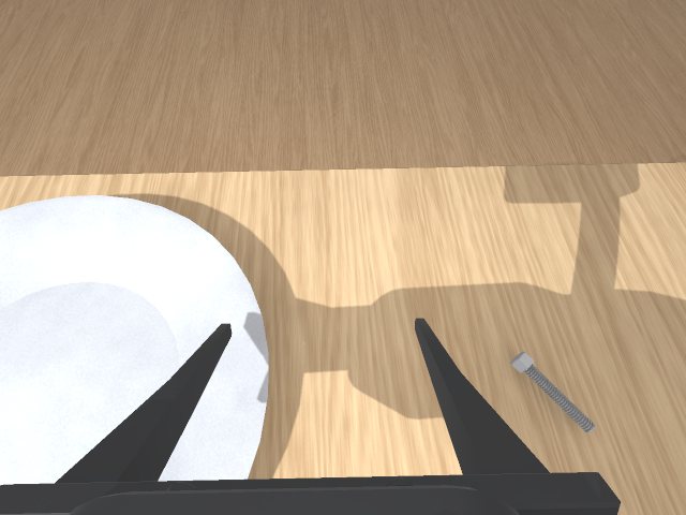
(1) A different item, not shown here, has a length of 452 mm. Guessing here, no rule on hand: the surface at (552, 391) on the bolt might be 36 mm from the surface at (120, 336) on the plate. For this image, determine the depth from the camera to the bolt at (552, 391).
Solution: 143 mm
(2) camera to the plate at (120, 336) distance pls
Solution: 145 mm
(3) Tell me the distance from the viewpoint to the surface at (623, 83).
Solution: 1319 mm
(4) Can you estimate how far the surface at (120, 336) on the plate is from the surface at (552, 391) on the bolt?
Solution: 181 mm
